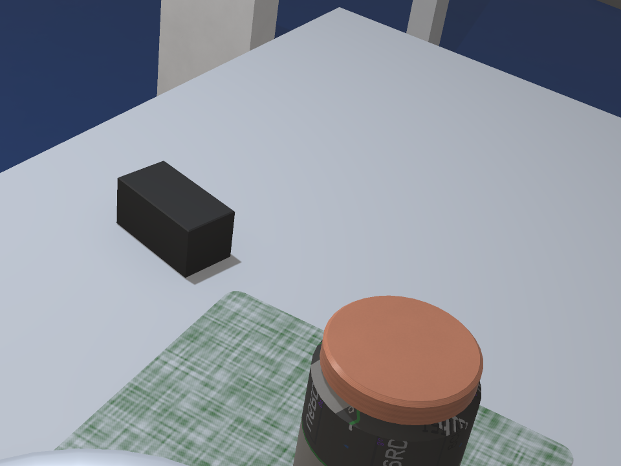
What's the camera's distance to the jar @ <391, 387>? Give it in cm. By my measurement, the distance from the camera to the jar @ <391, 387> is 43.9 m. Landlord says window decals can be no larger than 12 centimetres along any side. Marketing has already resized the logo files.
43.9 m can't be right. It looks like about 43.9 centimetres.
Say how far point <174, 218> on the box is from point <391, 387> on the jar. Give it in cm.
25.1 centimetres.
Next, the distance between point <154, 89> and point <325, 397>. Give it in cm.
182.7 centimetres.
